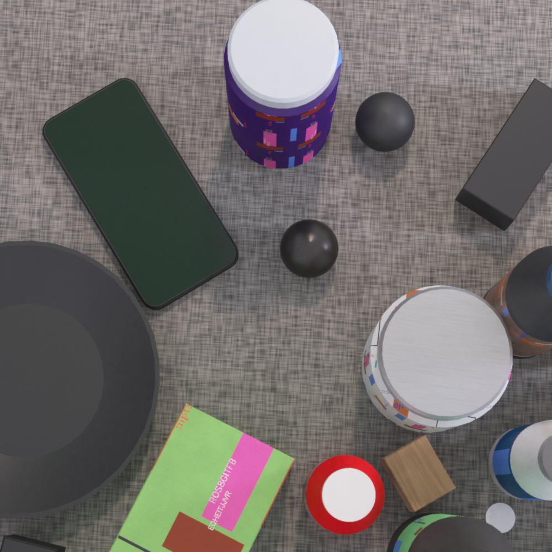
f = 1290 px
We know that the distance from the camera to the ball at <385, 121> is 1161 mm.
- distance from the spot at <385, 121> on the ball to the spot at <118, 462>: 385 mm
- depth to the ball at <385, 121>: 1161 mm
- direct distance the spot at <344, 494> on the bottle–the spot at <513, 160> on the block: 353 mm
